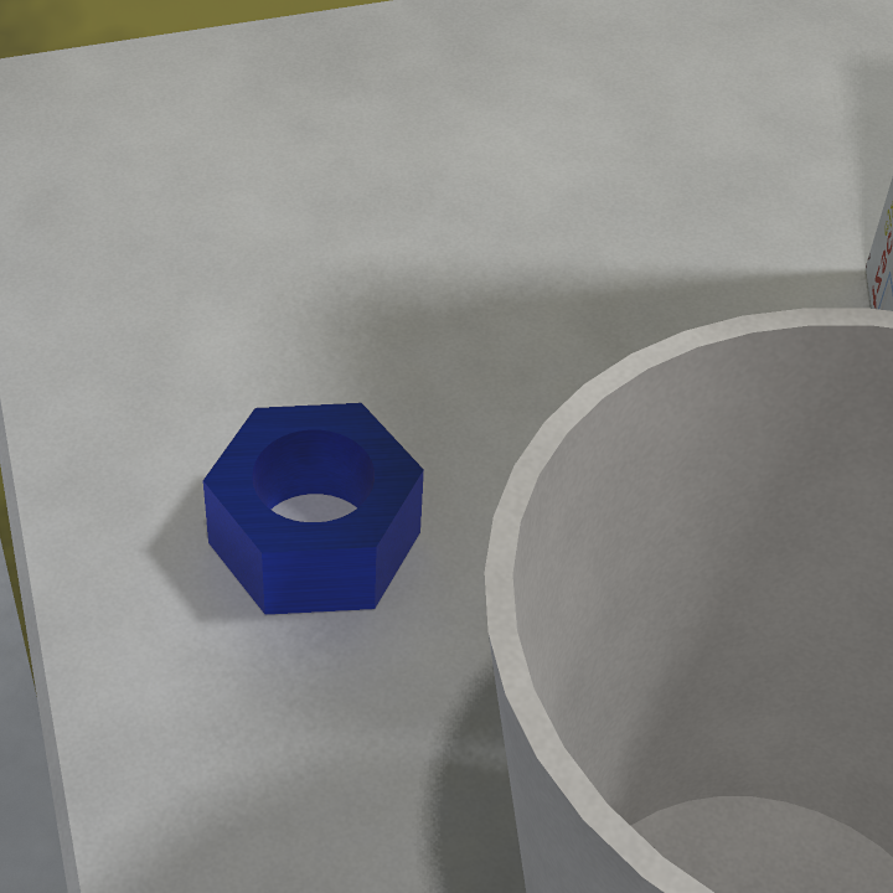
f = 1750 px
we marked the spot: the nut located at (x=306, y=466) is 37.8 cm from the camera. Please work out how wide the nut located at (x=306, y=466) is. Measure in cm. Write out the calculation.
Depth = 37.8 cm (your figure)
Edge pixels: (206, 513), (420, 503)
Size in pixels = √((420 − 206)² + (513 − 503)²) = 214 px
Physical size = depth × size in pixels ÷ focal length = 37.8 × 214 ÷ 1750 = 4.6 cm
